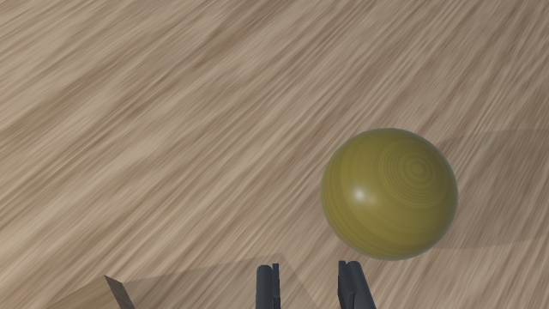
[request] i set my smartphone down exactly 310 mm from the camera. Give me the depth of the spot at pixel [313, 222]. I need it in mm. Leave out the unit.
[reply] 214
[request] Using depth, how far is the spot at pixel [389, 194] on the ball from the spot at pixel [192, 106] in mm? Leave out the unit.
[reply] 132
